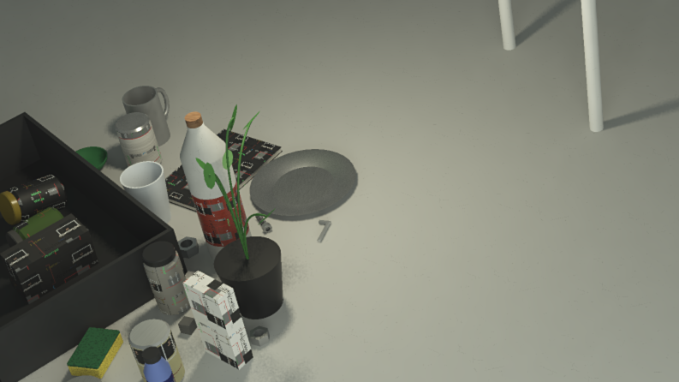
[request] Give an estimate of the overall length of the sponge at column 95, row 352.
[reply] About 10 centimetres
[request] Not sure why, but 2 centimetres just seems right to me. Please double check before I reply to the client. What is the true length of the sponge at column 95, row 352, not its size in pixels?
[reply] About 10 centimetres
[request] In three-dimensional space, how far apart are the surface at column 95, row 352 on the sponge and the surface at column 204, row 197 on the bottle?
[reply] About 35 centimetres
